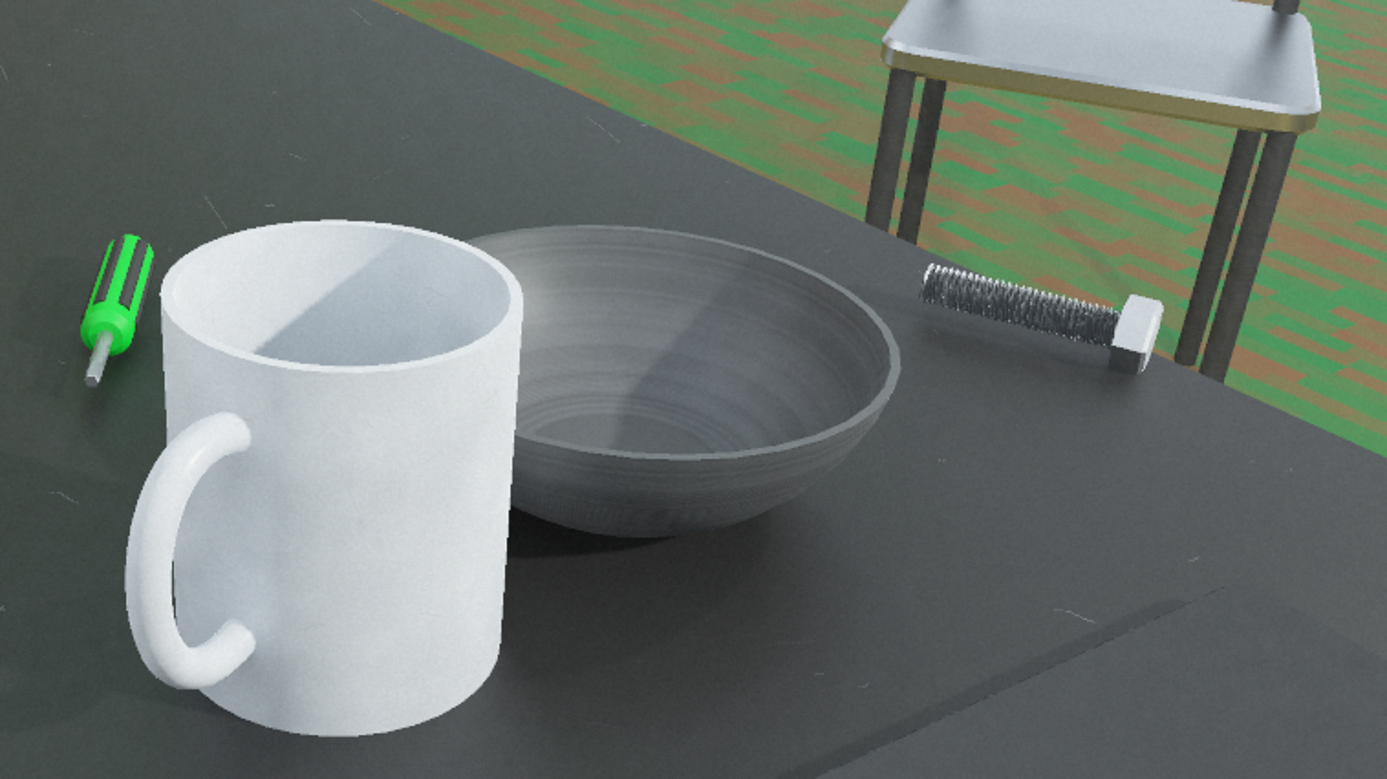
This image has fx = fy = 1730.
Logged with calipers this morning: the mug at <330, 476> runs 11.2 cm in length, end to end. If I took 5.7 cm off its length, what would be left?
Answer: 5.5 cm
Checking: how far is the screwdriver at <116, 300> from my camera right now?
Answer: 50.5 cm
